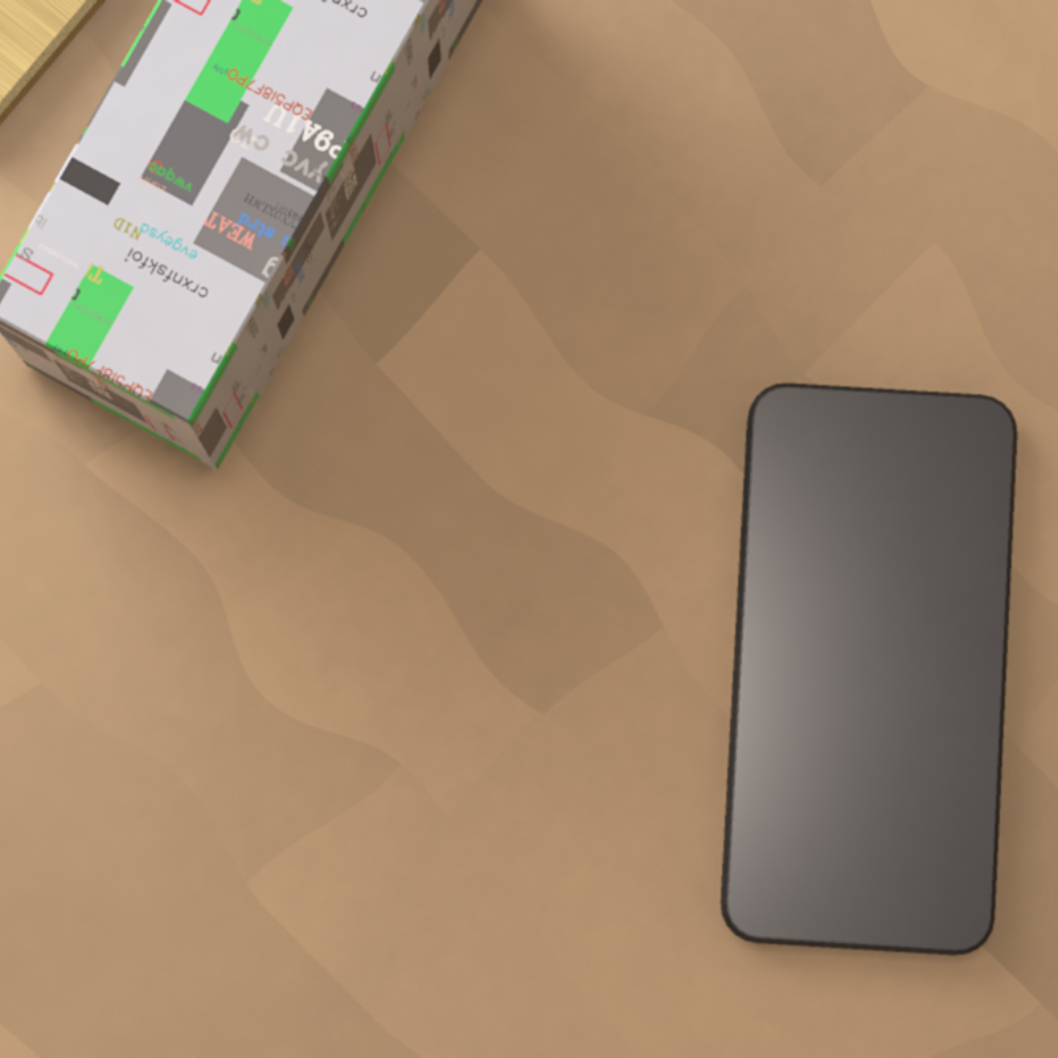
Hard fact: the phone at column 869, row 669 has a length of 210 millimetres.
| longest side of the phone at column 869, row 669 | 210 millimetres |
